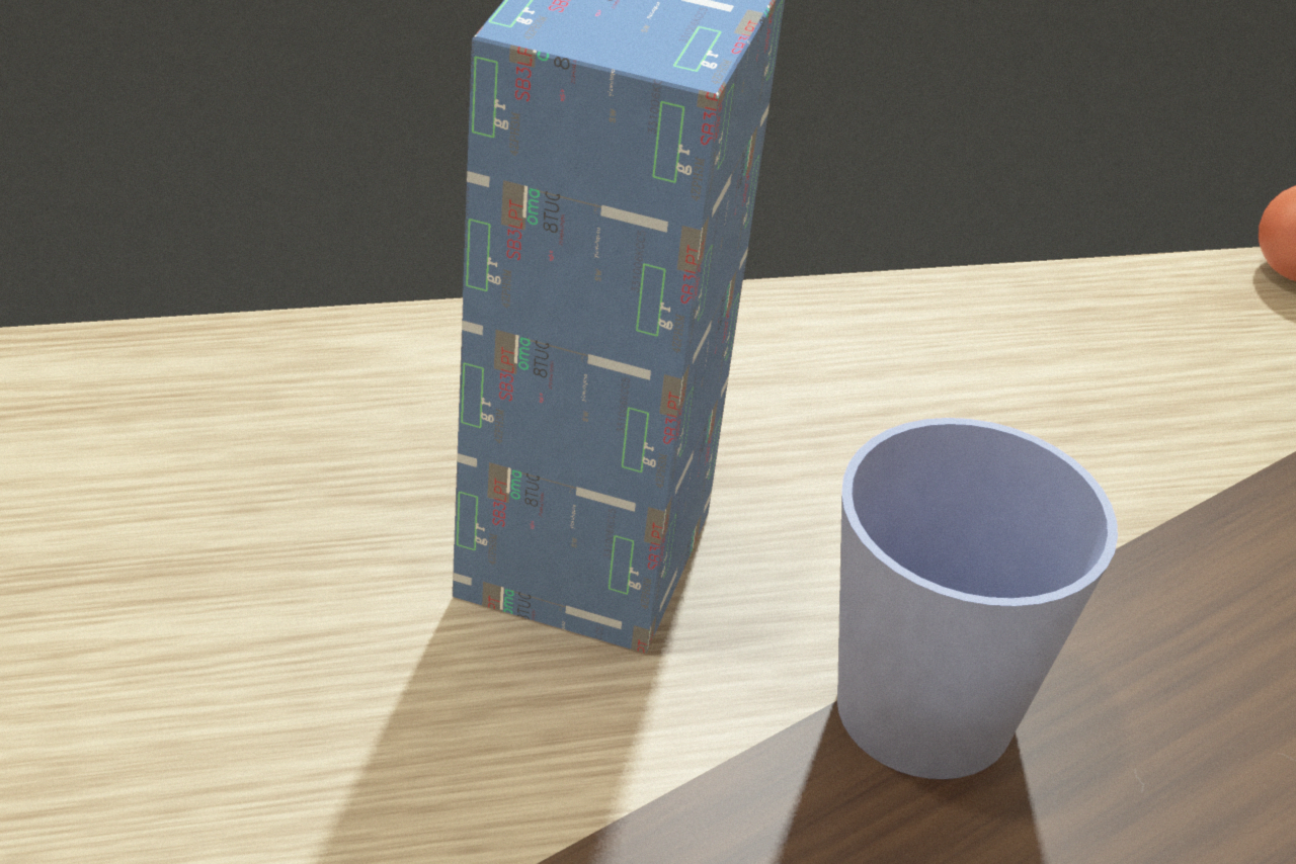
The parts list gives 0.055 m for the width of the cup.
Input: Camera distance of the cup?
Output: 0.473 m from the camera.
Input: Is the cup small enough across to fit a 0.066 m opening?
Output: Yes
